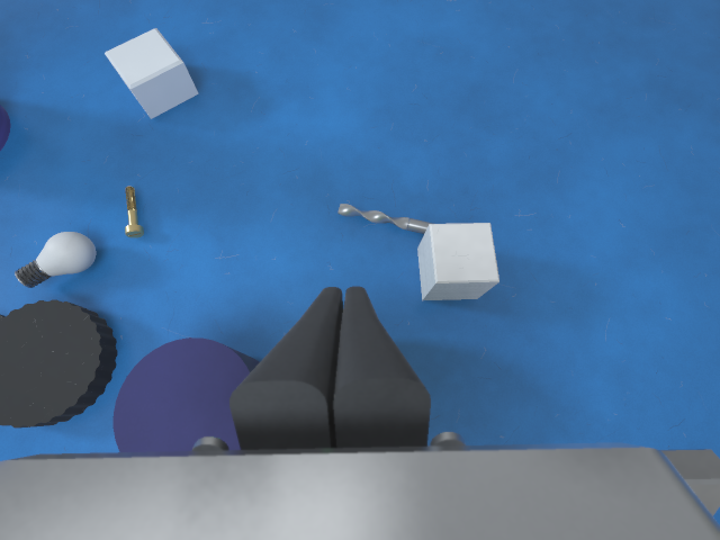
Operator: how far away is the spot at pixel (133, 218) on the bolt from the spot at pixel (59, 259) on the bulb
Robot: 4.2 cm
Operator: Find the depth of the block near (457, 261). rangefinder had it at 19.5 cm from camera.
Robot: 19.5 cm
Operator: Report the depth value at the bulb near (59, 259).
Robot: 20.5 cm
